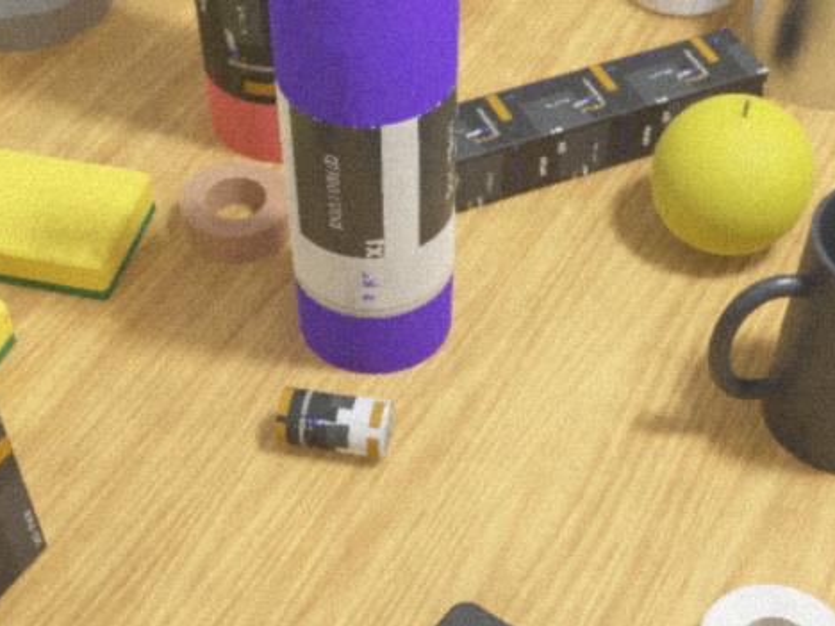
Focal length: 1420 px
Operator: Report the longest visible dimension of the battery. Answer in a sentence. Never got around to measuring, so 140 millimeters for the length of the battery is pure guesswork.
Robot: The true length of the battery, not its pixel size, is 52 millimeters.
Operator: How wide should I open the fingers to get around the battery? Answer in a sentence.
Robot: Edge to edge, the battery spans 24 millimeters.
